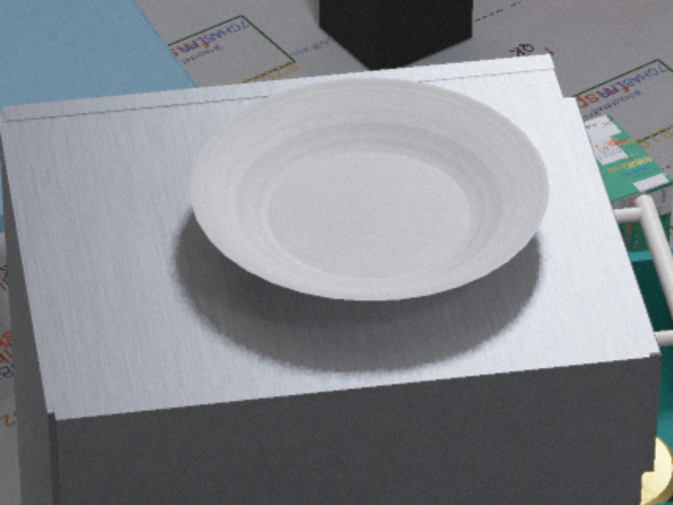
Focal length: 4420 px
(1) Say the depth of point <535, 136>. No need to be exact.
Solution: Somewhere near 242 cm.
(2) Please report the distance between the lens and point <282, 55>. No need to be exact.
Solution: Around 459 cm.
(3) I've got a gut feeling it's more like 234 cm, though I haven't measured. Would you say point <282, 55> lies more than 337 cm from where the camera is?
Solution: Yes.
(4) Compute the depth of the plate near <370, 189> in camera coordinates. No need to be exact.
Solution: I'd say 238 cm.
